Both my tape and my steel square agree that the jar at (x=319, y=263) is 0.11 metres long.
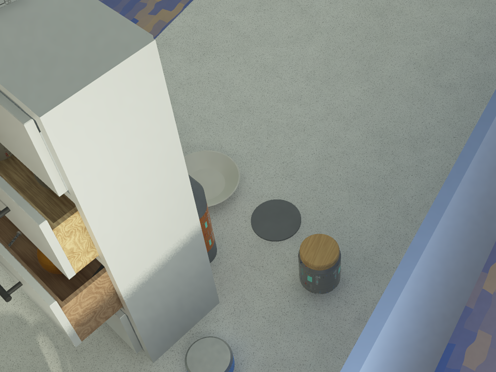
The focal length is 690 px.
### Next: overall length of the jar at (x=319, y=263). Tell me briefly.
That's given as 0.11 metres.

